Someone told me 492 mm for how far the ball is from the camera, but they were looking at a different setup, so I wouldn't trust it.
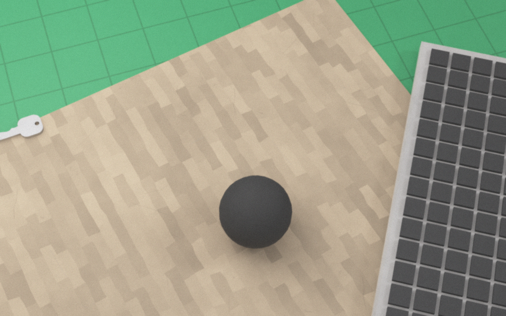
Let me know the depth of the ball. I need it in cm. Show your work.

True span: about 5.5 cm
Edges: (219, 212), (291, 212)
Span in the image = 291 - 219 = 72 px
Focal length: about 860 px
Depth = focal length * true span / span in the image = 860 * 5.5 / 72 = 65.7 cm
